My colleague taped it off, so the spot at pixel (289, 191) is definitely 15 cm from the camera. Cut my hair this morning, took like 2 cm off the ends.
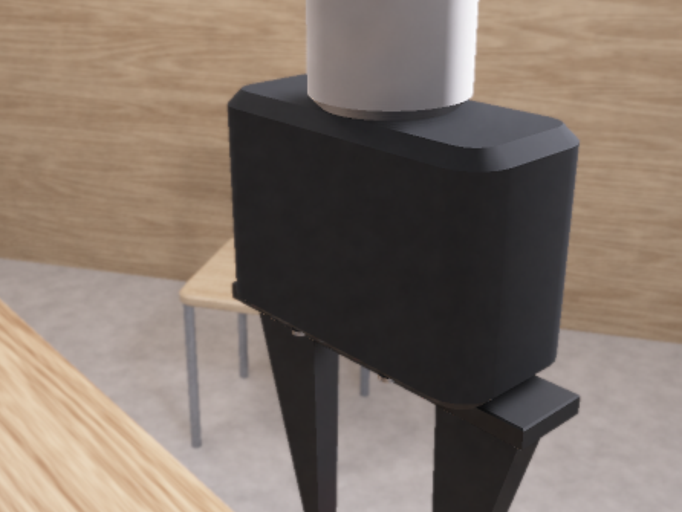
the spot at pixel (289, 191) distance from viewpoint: 15 cm
